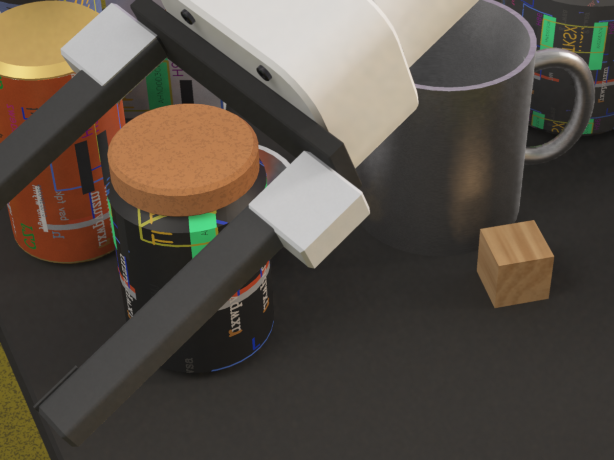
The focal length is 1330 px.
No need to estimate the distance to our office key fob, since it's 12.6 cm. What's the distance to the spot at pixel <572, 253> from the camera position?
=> 68.7 cm
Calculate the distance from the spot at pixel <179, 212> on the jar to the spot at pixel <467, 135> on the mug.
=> 15.6 cm
